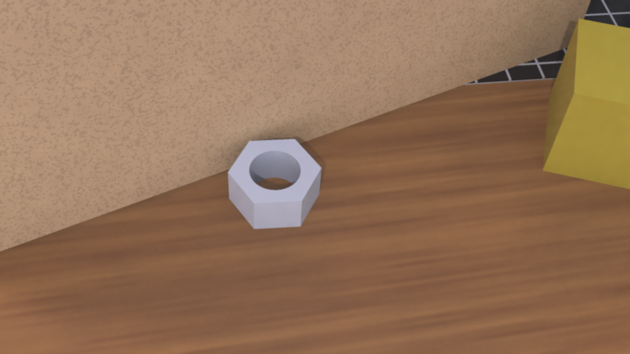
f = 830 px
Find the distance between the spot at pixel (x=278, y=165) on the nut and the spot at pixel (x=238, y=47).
Around 6.1 cm
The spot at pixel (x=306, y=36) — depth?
Around 31.2 cm
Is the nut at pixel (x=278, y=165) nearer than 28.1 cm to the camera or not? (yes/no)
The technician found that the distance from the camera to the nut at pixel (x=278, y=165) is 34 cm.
No
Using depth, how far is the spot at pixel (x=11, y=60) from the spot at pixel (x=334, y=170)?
Around 14.3 cm
